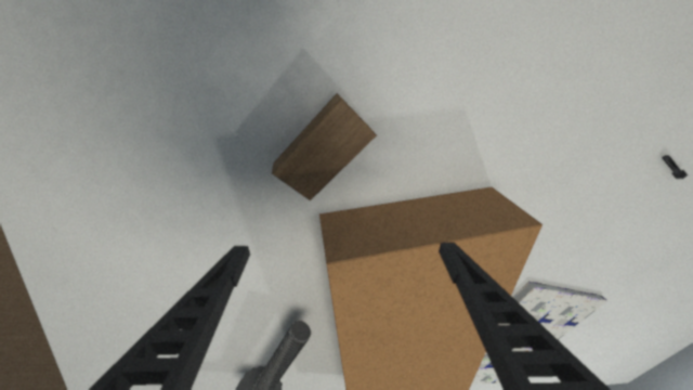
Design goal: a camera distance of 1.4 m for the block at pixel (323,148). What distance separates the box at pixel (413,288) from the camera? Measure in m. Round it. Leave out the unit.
0.17
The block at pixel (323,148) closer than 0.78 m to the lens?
yep
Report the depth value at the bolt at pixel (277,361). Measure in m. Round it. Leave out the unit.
0.23
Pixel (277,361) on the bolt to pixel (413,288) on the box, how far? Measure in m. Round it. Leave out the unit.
0.15
